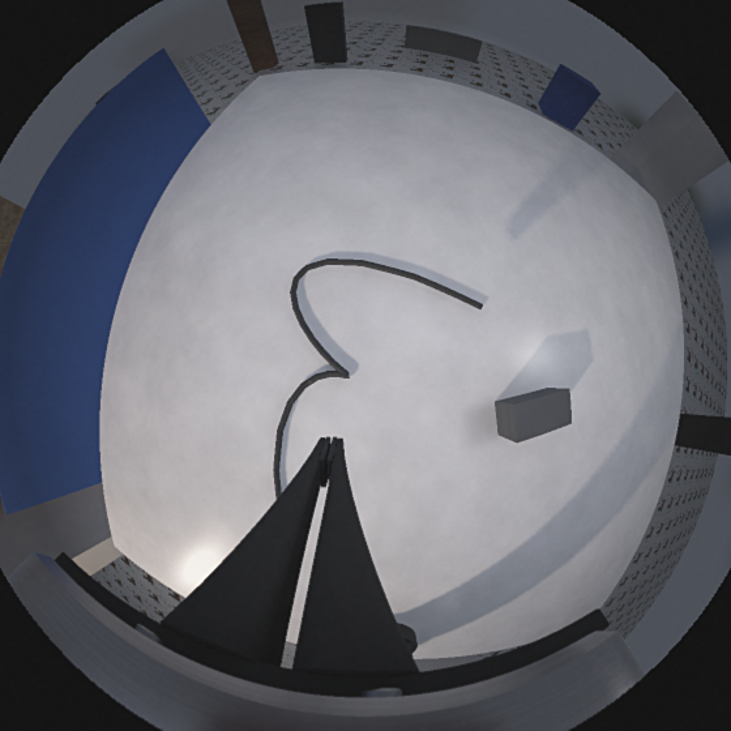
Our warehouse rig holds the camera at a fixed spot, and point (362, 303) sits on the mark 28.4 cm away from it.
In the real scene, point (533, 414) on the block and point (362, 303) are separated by 22.2 cm, point to point.
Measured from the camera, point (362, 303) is 28.4 cm away.
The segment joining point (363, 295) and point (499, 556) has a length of 39.8 cm.
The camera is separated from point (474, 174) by 29.2 cm.
